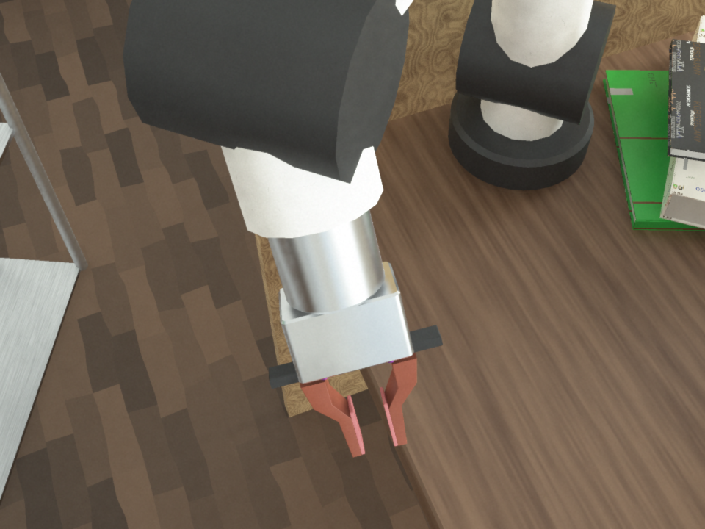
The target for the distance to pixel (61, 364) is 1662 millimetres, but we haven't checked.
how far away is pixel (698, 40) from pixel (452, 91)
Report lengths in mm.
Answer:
approximately 219 millimetres
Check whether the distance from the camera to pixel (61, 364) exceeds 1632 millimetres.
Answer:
nope
